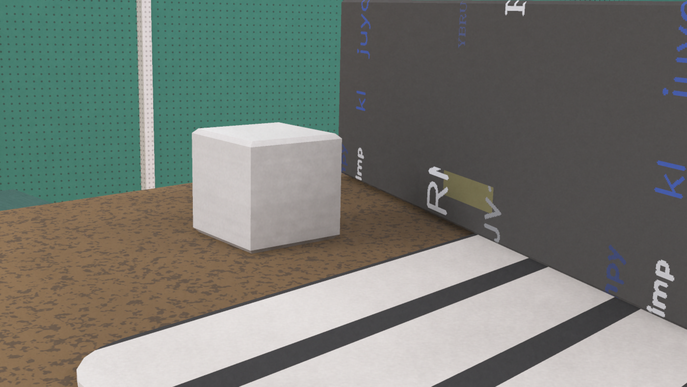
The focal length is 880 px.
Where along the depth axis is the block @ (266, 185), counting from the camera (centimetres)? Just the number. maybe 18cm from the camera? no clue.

21.7

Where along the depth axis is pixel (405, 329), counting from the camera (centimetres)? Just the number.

16.6

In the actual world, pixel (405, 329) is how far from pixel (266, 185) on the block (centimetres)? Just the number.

6.6

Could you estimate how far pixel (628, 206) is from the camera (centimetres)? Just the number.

18.1

